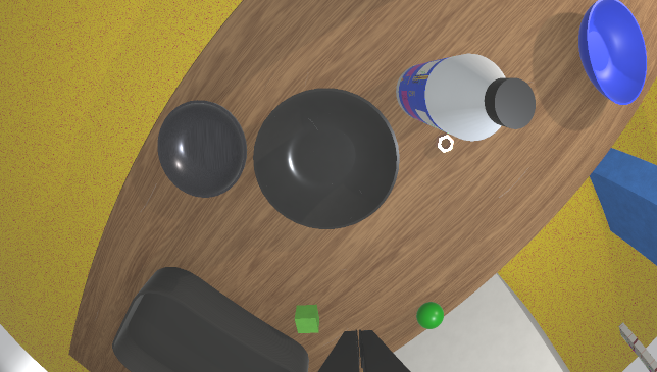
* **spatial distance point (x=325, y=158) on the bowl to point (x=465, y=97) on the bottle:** 20.2 cm.
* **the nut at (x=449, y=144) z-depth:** 34.3 cm.
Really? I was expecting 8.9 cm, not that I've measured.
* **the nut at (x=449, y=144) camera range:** 34.3 cm.
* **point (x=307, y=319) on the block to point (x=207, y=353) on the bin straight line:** 24.6 cm.
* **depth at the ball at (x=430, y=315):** 39.1 cm.
